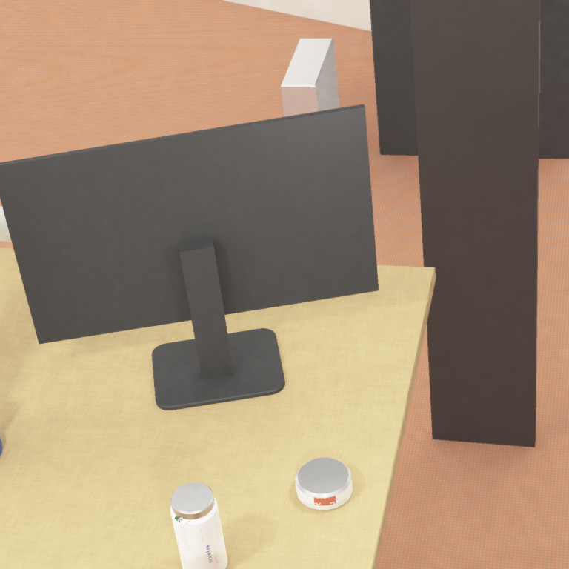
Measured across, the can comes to 0.08 meters.
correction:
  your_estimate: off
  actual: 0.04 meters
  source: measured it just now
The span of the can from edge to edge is 0.04 meters.
